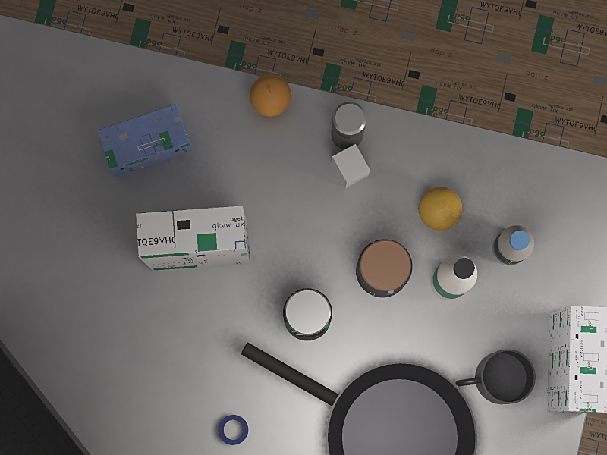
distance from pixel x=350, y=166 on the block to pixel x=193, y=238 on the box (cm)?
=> 32
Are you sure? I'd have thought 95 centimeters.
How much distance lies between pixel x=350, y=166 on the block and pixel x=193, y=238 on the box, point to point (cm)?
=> 32
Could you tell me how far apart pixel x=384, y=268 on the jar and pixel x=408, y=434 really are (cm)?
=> 28
